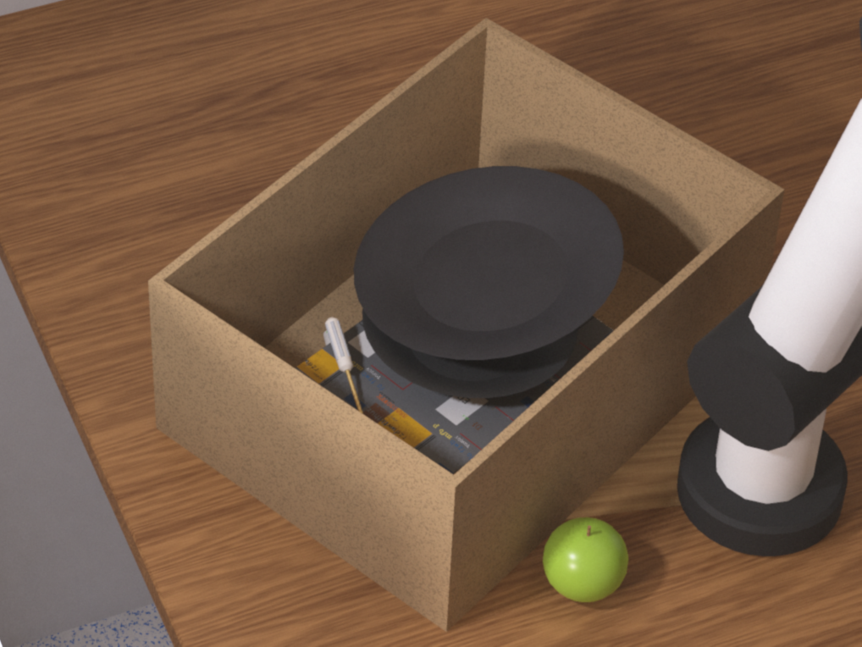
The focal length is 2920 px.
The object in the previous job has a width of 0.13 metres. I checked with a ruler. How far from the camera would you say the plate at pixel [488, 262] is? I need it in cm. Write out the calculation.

True span ≈ 21.1 cm
Edge pixels: (354, 279), (622, 246)
Span in the image = √((622 − 354)² + (279 − 246)²) = 270 px
Distance = focal length × true span ÷ span in the image = 2920 × 21.1 ÷ 270 = 228.2 cm
